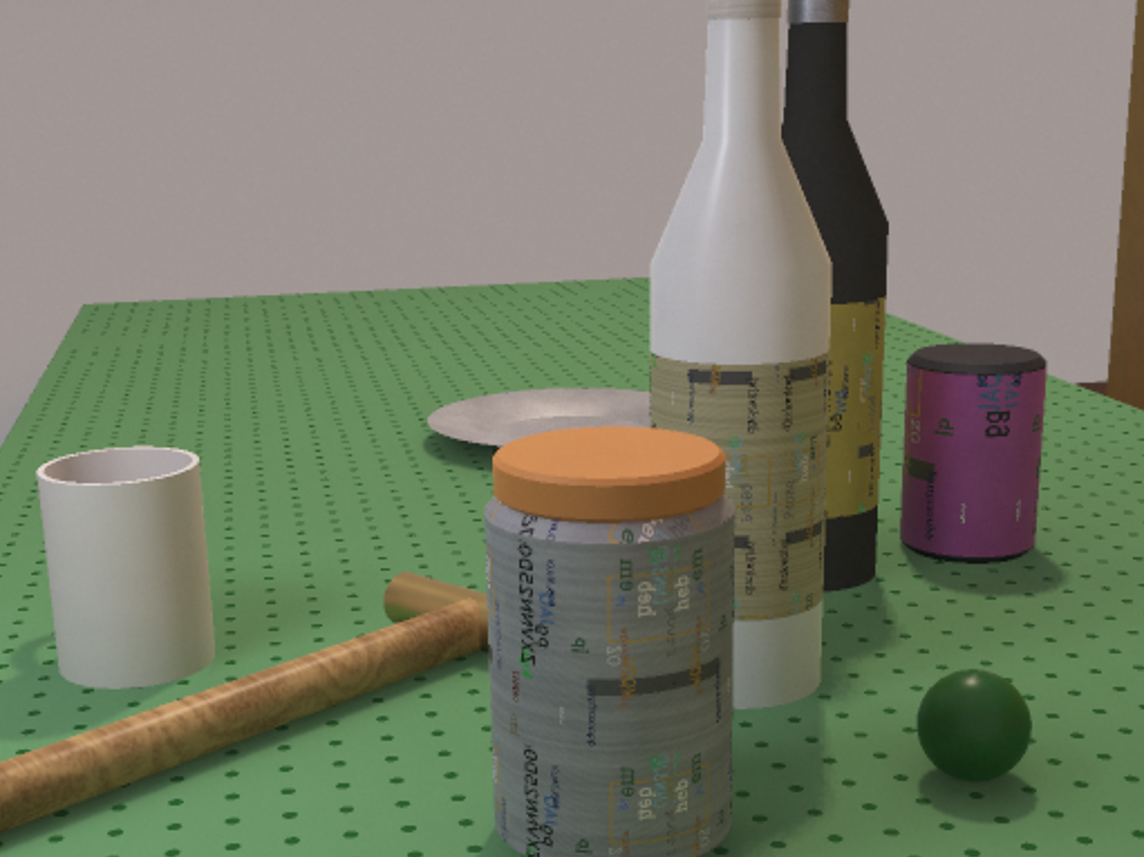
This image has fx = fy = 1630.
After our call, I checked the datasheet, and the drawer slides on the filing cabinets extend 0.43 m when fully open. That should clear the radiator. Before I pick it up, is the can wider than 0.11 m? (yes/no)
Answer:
No
